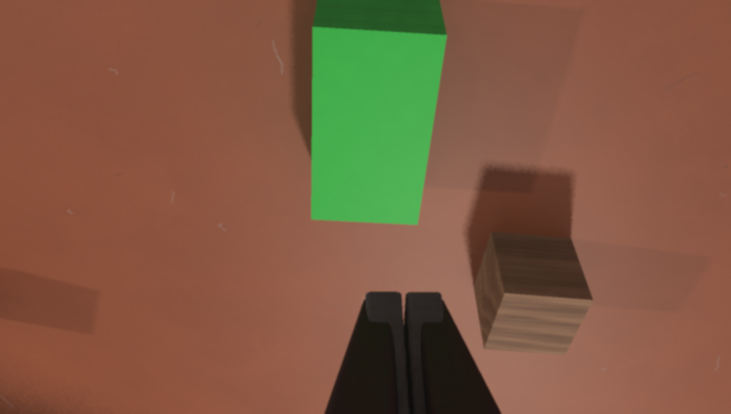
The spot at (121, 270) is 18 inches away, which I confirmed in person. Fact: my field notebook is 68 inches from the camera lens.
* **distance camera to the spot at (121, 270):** 18 inches.
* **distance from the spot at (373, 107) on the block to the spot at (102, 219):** 9 inches.
